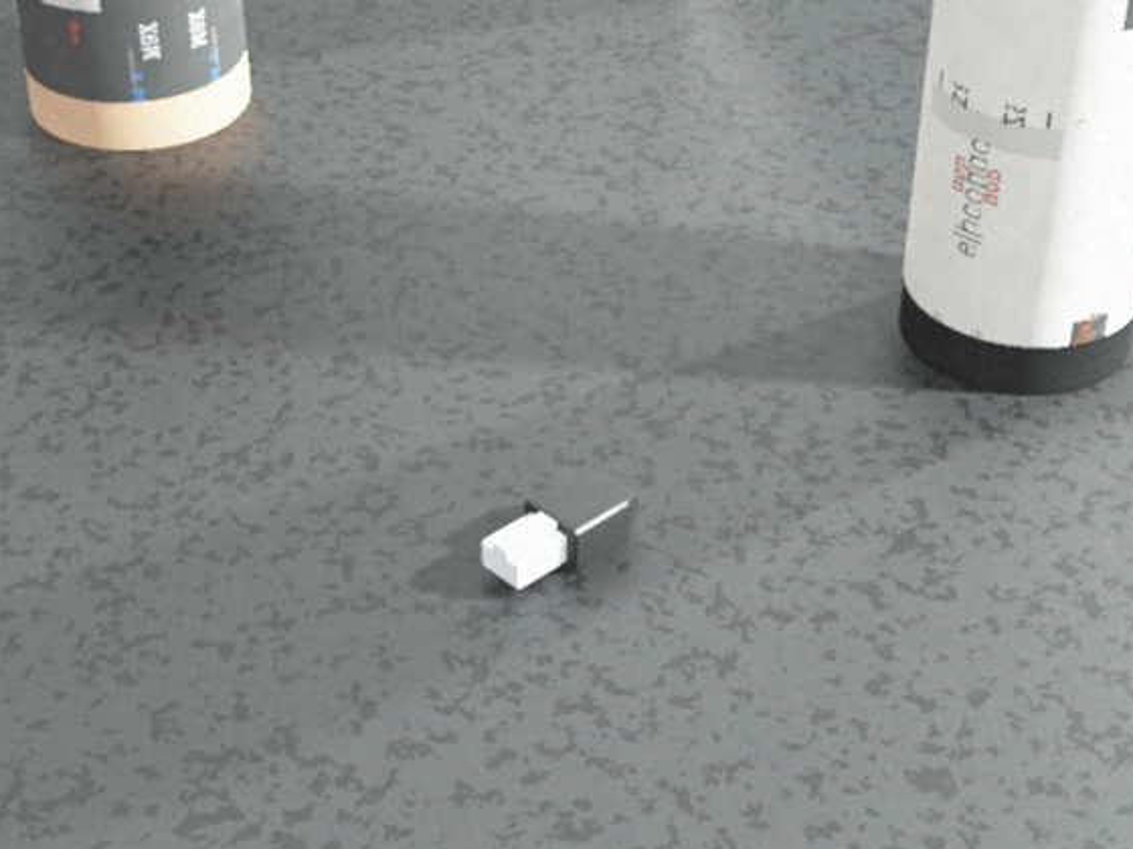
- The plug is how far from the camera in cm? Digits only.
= 50.5
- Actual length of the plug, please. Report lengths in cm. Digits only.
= 3.8
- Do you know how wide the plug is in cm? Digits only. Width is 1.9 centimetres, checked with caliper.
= 1.9
